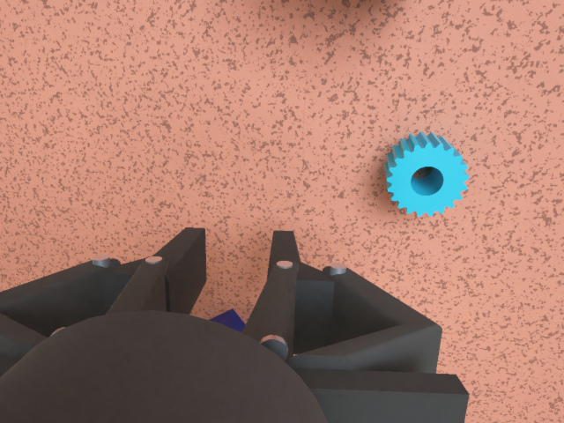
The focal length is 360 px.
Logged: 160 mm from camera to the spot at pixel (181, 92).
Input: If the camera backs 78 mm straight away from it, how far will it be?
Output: 238 mm.
